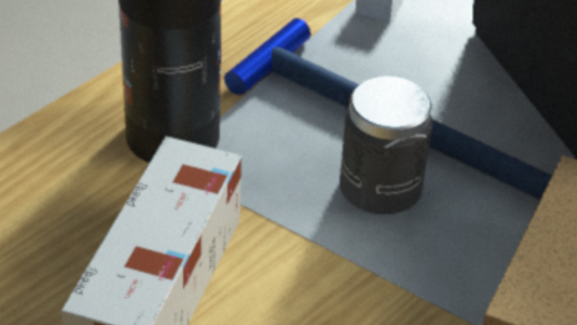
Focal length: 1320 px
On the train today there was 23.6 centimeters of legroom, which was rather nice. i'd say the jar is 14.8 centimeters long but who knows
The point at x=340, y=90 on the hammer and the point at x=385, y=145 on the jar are 16.4 centimeters apart.
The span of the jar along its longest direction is 11.8 centimeters.
